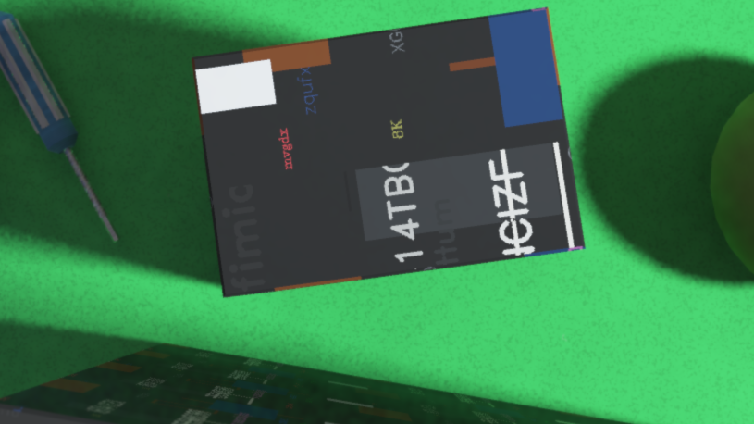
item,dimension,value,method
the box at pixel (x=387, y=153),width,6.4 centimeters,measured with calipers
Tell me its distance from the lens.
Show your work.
True span = 6.4 cm, as given
Opposite edges: (370, 32), (404, 273)
Span in the image = sqrt((404 - 370)^2 + (273 - 32)^2) = 243 px
Focal length: about 1510 px
Distance from the camera = focal length * true span / span in the image = 1510 * 6.4 / 243 = 39.8 cm
